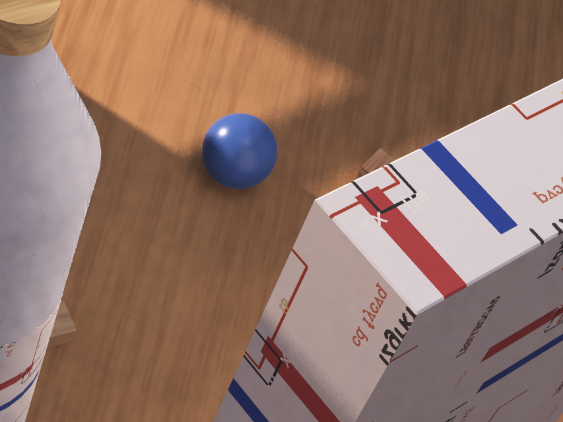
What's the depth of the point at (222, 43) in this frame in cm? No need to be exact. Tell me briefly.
I'd say 104 cm.
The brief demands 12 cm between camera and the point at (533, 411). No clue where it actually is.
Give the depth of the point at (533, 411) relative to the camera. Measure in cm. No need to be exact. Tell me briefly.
It's roughly 80 cm from the lens.
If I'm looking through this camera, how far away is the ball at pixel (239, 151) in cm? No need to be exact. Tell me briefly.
Depth: 94 cm.
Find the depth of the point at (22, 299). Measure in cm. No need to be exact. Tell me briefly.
66 cm.
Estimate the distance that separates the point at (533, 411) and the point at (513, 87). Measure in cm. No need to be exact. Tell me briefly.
About 34 cm apart.
